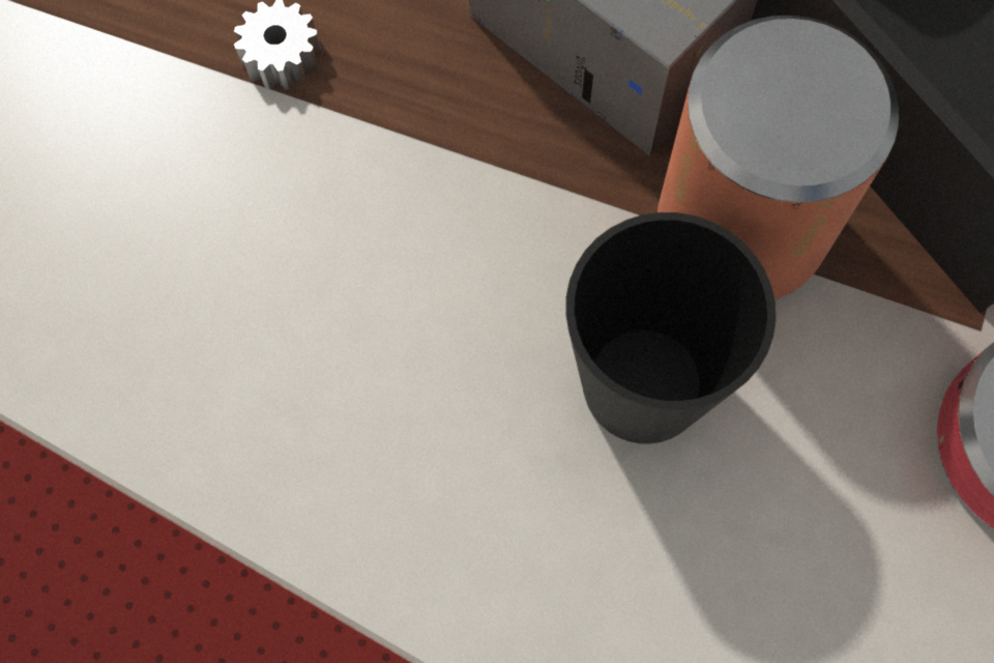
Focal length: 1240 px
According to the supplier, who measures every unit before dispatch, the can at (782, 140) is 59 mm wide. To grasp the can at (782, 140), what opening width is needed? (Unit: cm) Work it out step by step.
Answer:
Actual size ≈ 5.9 cm (given)
Answer: 5.9 cm
